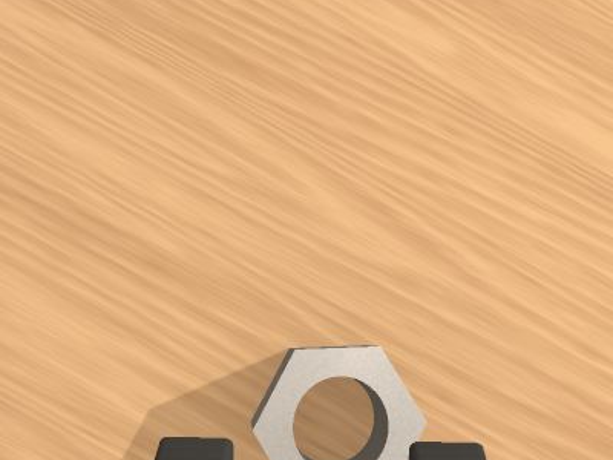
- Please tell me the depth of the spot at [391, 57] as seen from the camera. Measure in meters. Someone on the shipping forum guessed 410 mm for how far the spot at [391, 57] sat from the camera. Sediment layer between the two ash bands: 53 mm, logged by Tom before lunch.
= 0.191
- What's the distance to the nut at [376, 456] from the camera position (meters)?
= 0.164
